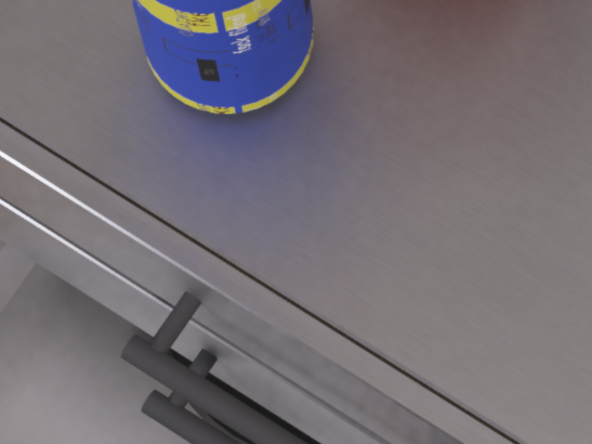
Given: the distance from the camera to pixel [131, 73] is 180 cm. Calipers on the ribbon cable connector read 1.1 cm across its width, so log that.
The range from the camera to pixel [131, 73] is 180 cm.
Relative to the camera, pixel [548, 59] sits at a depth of 179 cm.
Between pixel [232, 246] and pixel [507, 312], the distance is 13 cm.
